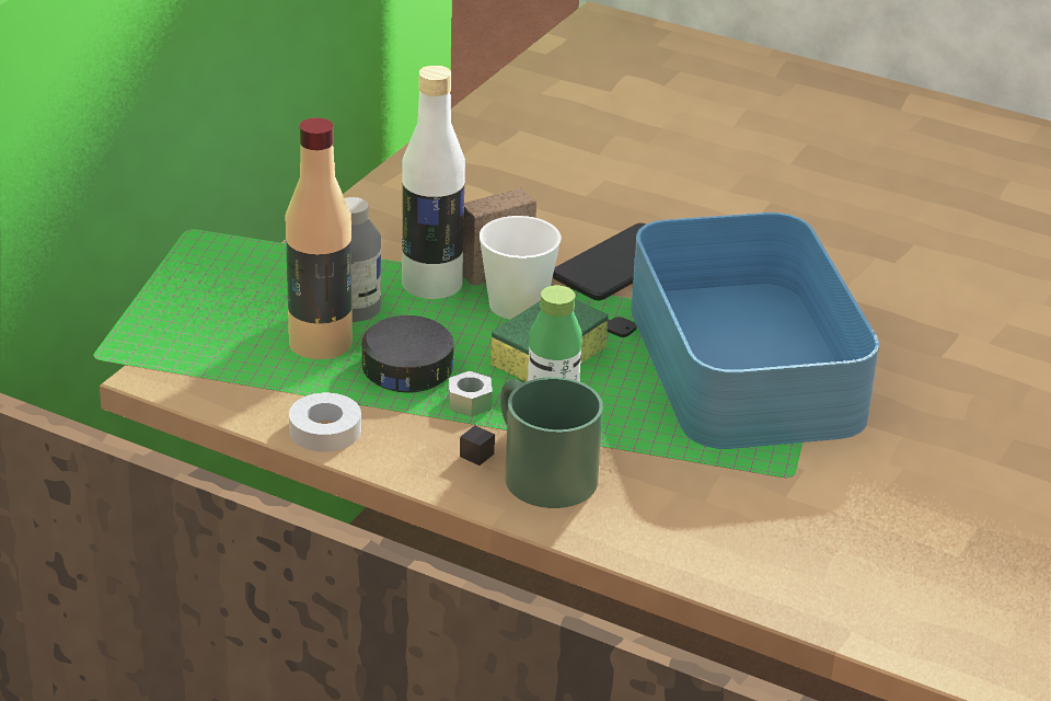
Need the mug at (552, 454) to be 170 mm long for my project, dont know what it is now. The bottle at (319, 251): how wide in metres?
0.06
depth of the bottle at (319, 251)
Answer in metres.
2
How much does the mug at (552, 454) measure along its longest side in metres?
0.11
